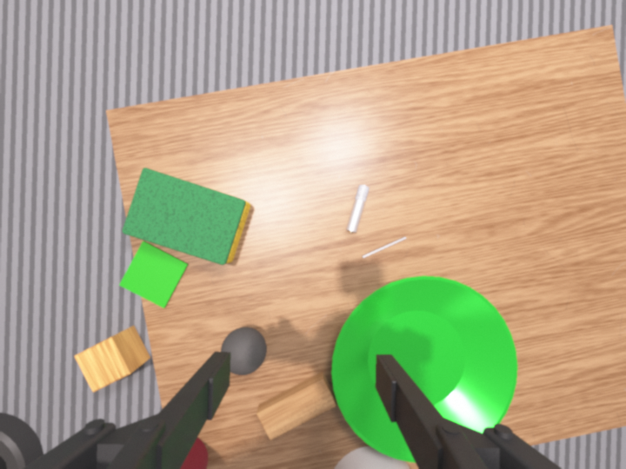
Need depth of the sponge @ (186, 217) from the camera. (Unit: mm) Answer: 248 mm
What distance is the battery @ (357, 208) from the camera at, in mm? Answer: 271 mm
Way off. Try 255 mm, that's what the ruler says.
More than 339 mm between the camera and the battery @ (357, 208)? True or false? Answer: False
